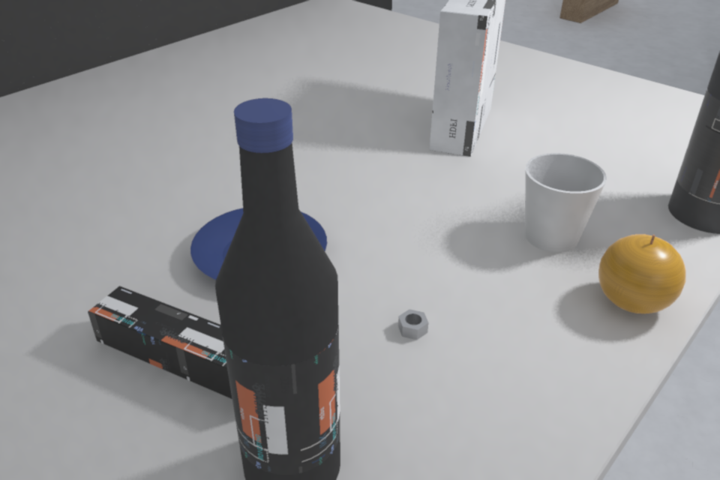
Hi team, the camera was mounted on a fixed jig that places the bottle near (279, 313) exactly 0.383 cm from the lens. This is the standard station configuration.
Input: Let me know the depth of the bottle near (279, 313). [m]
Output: About 0.383 m, going by the photo. Is 0.383 cm a typo?
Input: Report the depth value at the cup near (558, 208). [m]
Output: Roughly 0.707 m.
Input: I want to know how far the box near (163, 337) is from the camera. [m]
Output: Roughly 0.58 m.
